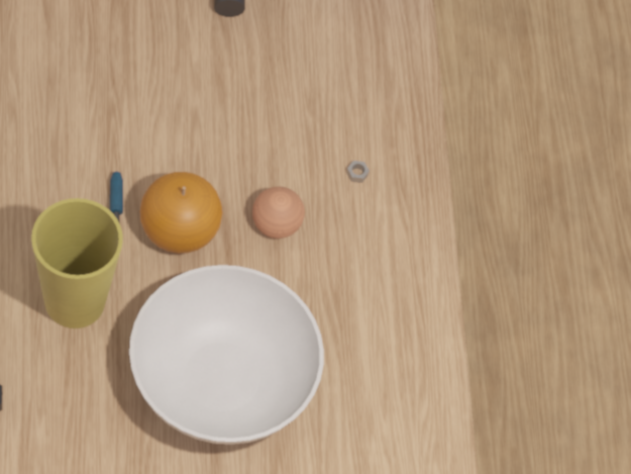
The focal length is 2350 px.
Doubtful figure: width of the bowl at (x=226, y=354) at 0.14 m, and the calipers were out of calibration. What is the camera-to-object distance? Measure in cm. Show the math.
Physical span ≈ 15.0 cm
Endpoints: (130, 354), (322, 354)
Span in the image = 322 - 130 = 192 px
Distance = focal length * physical span / span in the image = 2350 * 15.0 / 192 = 183.6 cm
